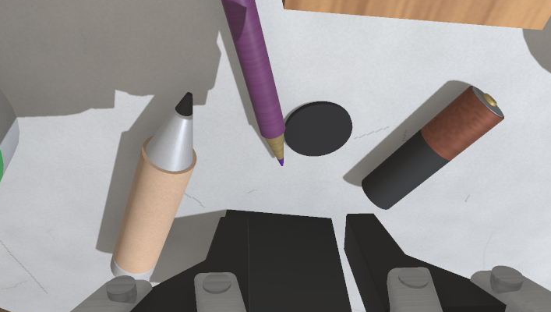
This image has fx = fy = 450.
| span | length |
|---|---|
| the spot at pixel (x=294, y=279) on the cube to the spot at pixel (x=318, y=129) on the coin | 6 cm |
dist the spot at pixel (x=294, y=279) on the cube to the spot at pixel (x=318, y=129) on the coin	6 cm.
